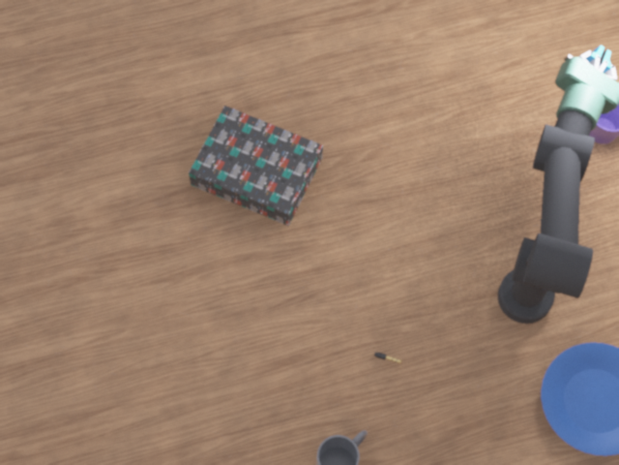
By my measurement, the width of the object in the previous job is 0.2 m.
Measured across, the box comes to 0.22 m.
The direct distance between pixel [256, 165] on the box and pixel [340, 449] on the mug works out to 0.57 m.
